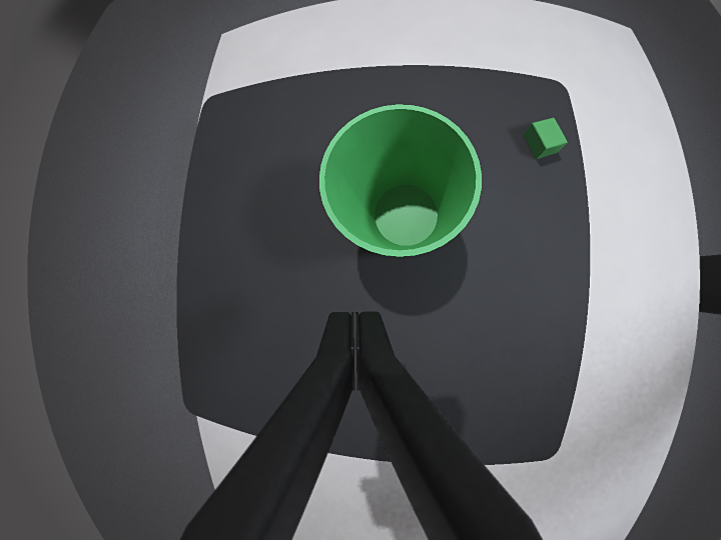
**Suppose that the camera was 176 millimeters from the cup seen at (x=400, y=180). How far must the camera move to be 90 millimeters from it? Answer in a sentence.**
That would be 86 millimeters.

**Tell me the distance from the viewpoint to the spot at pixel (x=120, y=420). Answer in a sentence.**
It's 1088 millimeters away.

